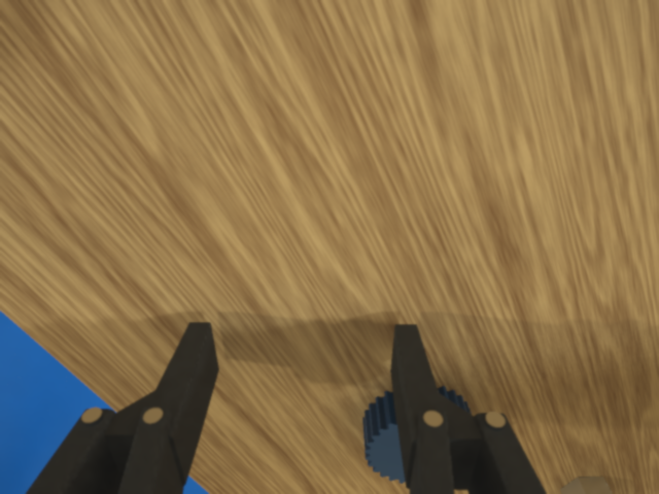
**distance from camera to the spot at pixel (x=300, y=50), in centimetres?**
Estimated at 11 cm.

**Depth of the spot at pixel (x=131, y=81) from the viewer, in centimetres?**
It's 11.4 cm away.

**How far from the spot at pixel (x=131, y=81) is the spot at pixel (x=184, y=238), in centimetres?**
4.5 cm or so.

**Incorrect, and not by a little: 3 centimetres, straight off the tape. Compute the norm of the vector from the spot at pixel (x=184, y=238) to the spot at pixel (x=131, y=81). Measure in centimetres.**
The answer is 3 cm.

